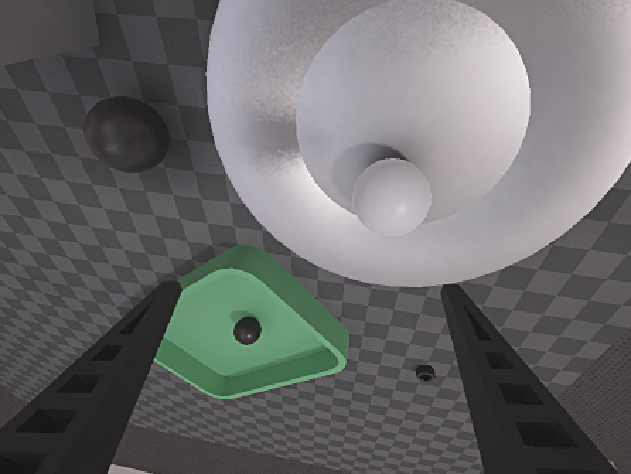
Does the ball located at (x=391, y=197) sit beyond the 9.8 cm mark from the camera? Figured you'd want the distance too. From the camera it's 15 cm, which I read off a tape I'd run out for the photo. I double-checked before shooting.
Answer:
Yes.
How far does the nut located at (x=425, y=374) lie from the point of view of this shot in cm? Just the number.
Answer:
29.3
